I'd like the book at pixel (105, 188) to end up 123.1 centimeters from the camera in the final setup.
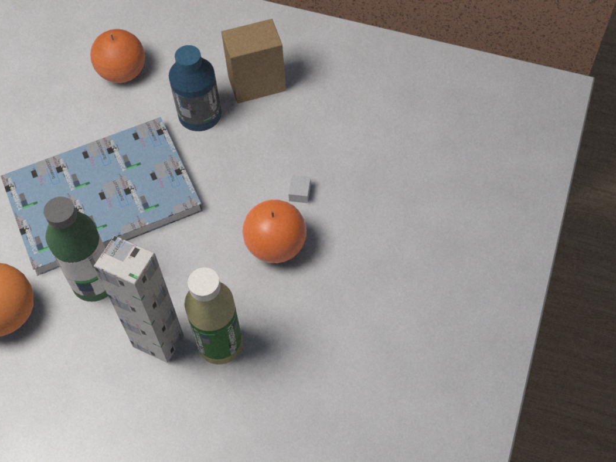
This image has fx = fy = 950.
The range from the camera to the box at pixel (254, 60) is 114.5 centimeters.
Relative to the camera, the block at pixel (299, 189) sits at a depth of 112.3 centimeters.
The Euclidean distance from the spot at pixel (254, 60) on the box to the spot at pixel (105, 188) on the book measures 23.4 centimeters.
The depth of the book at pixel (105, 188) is 112.9 centimeters.
